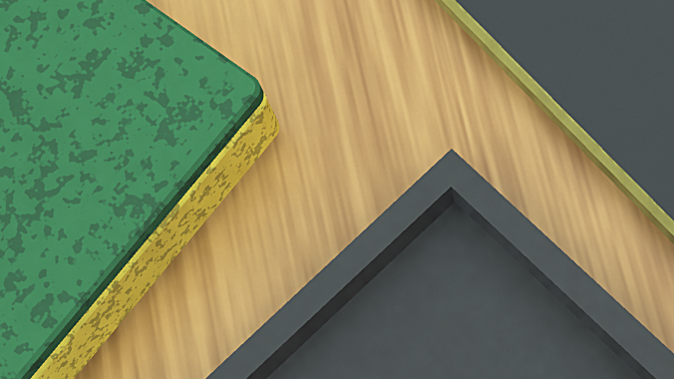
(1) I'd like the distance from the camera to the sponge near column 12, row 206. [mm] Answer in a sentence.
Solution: Relative to the camera, the sponge near column 12, row 206 sits at a depth of 336mm.
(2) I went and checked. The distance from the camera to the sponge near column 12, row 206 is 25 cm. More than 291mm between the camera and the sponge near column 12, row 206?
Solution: No
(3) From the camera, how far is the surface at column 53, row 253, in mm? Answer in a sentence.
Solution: The distance between the lens and the surface at column 53, row 253 is 246mm.
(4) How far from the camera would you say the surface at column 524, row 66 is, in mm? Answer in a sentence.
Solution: Measured from the camera, the surface at column 524, row 66 is 259mm away.
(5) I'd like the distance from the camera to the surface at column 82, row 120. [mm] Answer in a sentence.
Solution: In camera coordinates, the surface at column 82, row 120 has a depth of 254mm.
